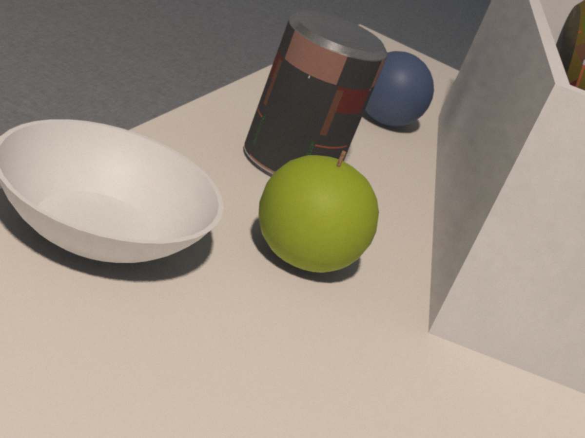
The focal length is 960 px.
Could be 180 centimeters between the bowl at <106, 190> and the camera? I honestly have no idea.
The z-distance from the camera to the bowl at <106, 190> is 59 centimeters.
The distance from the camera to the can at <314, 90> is 66 centimeters.
